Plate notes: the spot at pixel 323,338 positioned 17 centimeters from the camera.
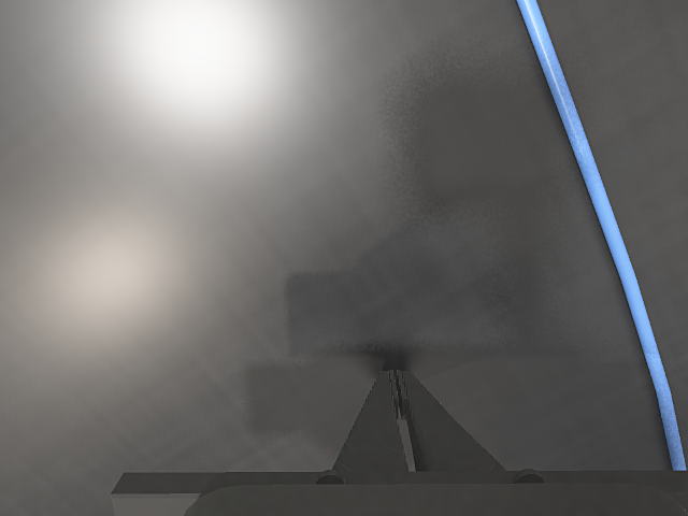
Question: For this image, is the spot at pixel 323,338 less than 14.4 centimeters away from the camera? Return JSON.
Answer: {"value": false}

